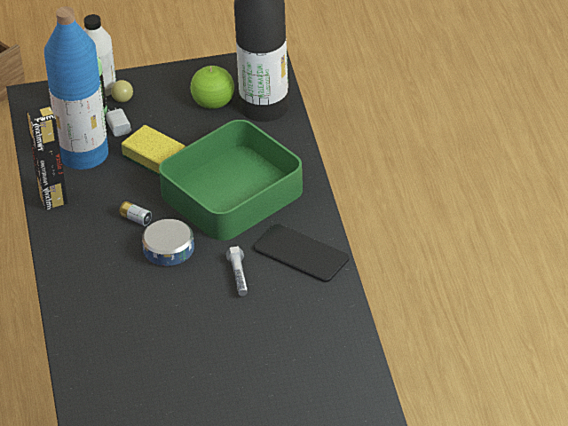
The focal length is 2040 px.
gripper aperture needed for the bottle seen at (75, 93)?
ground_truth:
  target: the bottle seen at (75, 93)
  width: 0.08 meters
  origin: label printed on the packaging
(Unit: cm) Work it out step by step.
Real span ≈ 8.0 cm (from the question)
Answer: 8.0 cm
